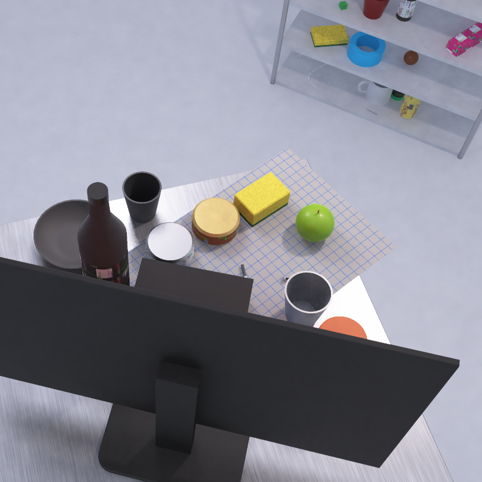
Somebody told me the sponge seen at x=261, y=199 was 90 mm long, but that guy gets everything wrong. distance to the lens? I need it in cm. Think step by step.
Real size ≈ 9.5 cm
Endpoints: (239, 213), (283, 184)
Size in the image = √((283 - 239)² + (213 - 184)²) = 53 px
Focal length ≈ 820 px
Depth = focal length · real size / size in the image = 820 · 9.5 / 53 = 147.0 cm
